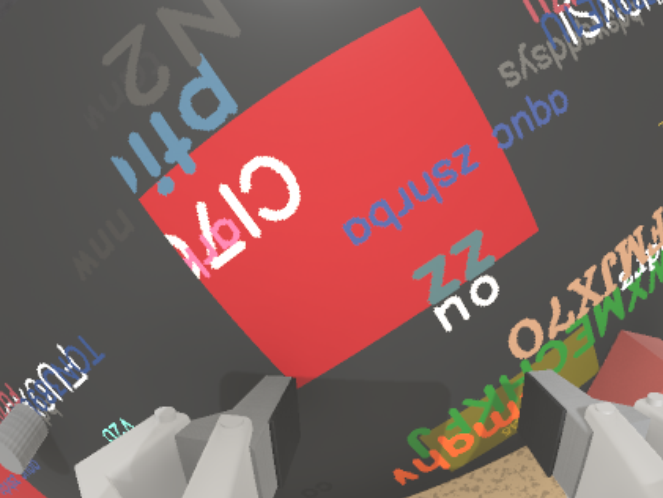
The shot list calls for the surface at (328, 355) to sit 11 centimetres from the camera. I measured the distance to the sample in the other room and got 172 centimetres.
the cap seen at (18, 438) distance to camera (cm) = 8
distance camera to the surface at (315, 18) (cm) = 7
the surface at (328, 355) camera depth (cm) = 10
